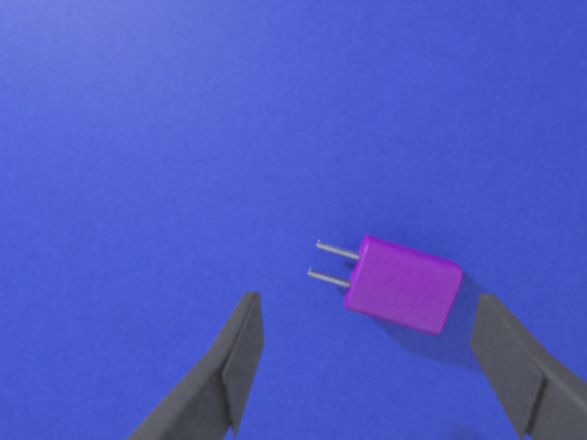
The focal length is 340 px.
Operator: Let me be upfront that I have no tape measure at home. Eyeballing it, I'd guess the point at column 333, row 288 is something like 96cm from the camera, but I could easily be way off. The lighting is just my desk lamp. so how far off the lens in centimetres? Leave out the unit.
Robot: 15.5
